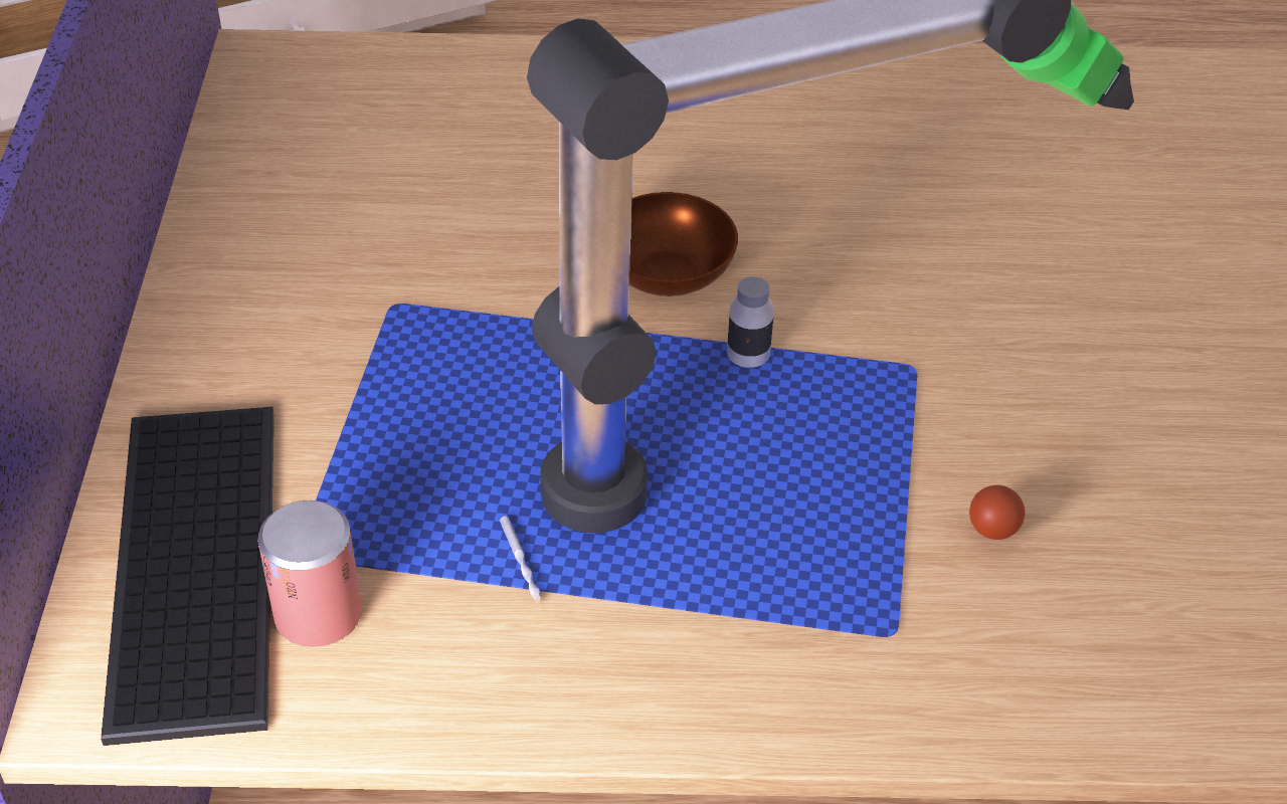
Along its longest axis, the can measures 0.4 feet.
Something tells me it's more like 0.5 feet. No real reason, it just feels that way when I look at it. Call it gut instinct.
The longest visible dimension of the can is 0.4 feet.
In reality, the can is 0.2 feet wide.
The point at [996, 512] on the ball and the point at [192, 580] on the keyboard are 2.3 feet apart.
